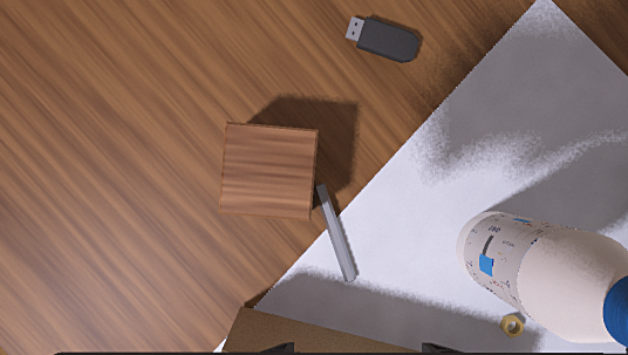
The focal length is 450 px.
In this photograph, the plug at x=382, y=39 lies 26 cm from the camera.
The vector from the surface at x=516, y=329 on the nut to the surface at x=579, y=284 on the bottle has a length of 12.3 cm.
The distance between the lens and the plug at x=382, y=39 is 26 cm.
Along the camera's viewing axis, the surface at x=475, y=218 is 26.6 cm out.
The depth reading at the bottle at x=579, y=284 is 16.3 cm.
